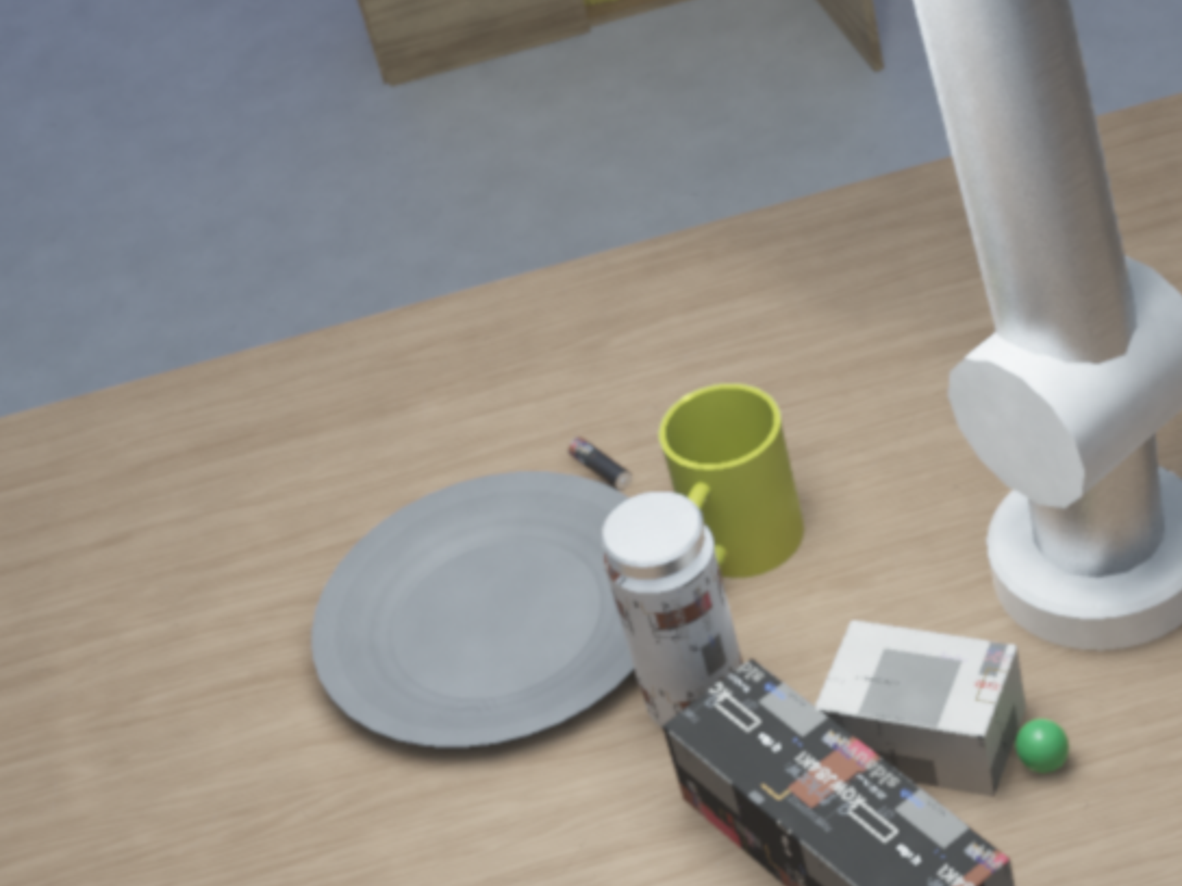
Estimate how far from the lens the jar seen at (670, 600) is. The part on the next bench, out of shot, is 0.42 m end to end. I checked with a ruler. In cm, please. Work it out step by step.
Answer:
Actual span ≈ 12.2 cm
Edge pixels: (641, 495), (698, 695)
Span in pixels = √((698 − 641)² + (695 − 495)²) = 208 px
Focal length ≈ 2700 px
Distance from the camera = focal length × actual span ÷ span in pixels = 2700 × 12.2 ÷ 208 = 158.4 cm
